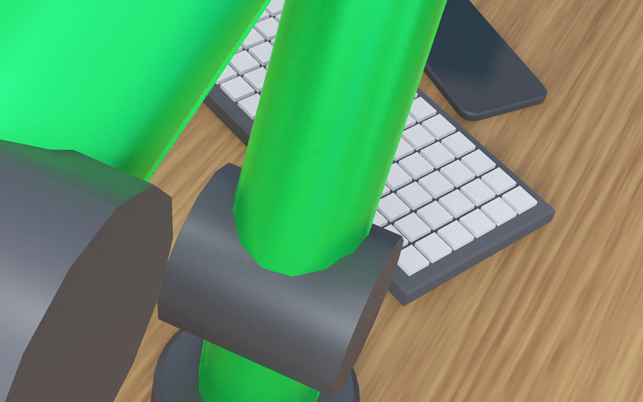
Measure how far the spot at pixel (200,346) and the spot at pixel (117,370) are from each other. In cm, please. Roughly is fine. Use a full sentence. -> As the crow flies, the spot at pixel (200,346) to the spot at pixel (117,370) is 37 centimeters.
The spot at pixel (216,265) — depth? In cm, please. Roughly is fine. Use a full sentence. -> The distance from the camera to the spot at pixel (216,265) is 58 centimeters.
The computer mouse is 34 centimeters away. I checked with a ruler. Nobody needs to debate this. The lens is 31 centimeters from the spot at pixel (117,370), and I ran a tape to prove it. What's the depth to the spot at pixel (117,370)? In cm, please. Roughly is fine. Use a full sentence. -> In camera coordinates, the spot at pixel (117,370) has a depth of 31 centimeters.
